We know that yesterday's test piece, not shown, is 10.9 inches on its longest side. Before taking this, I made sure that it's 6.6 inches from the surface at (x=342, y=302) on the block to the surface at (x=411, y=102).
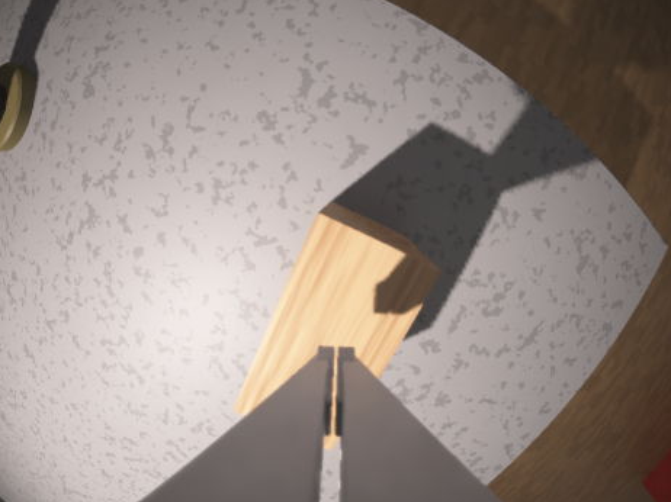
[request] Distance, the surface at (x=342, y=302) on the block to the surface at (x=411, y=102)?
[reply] 6.6 inches
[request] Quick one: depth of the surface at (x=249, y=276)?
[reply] 10.8 inches
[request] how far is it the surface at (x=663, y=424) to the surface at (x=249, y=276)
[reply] 114.6 inches
